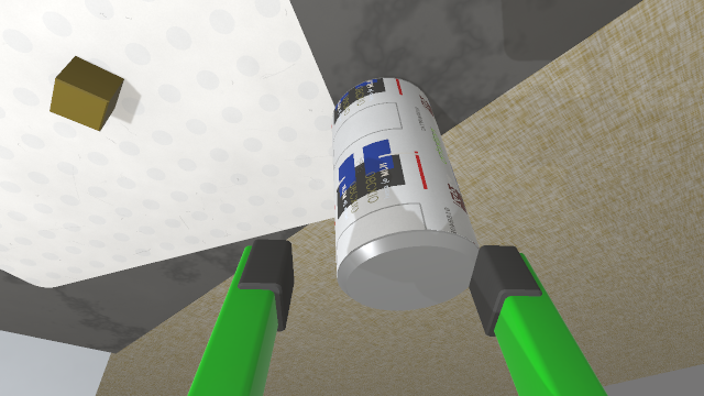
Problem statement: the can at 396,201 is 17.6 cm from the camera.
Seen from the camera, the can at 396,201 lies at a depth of 17.6 cm.
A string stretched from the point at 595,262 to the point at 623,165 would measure 75.4 cm.
